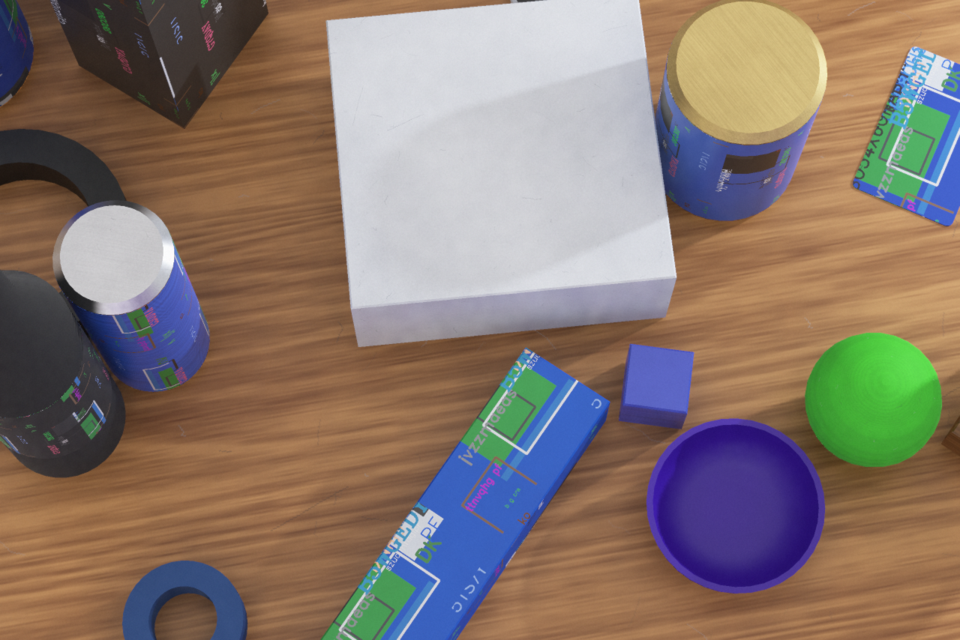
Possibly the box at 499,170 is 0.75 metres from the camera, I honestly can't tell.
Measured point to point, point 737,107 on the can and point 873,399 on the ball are 0.15 metres apart.
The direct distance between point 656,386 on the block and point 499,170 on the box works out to 0.13 metres.
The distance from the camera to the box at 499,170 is 0.99 metres.
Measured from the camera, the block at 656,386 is 1 metre away.
